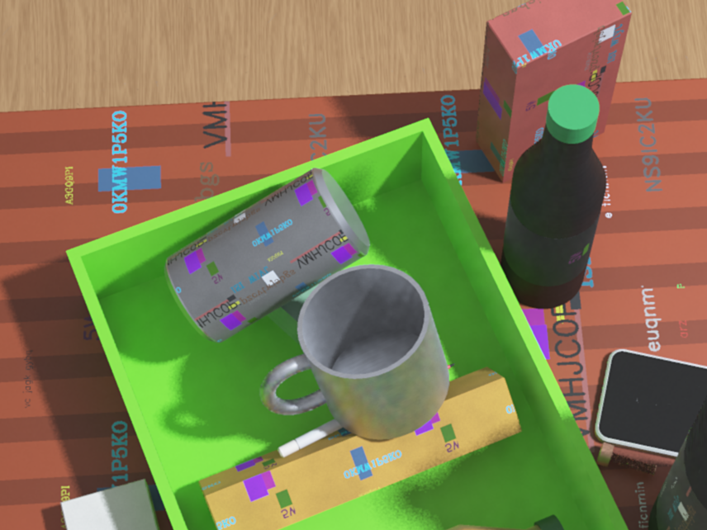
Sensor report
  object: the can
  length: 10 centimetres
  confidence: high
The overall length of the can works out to 10 centimetres.
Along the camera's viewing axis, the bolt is 89.1 centimetres out.
